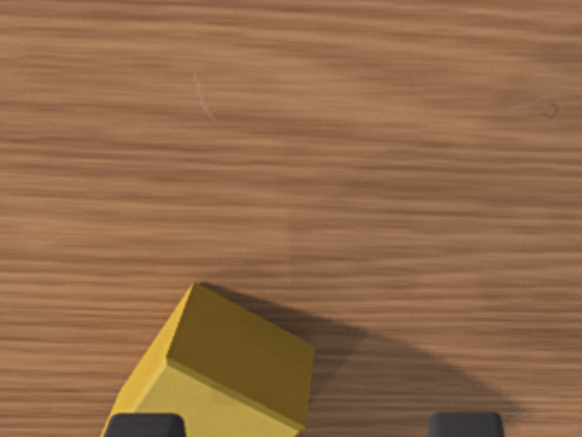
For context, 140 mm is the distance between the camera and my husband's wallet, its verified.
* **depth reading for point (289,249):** 165 mm
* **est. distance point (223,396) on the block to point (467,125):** 65 mm
